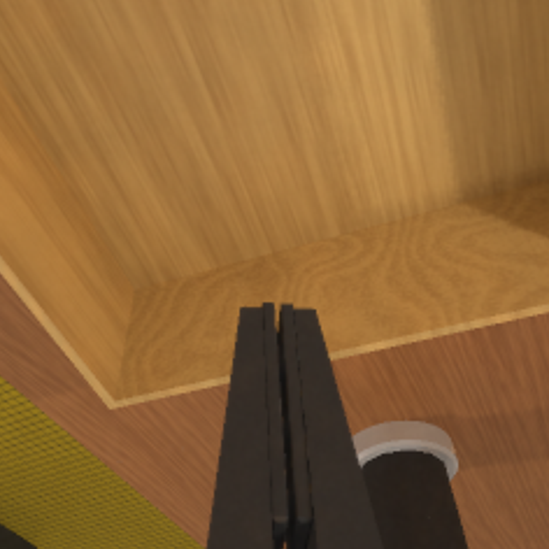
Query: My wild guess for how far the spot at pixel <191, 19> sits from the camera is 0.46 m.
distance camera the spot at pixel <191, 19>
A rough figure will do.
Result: Around 0.28 m.
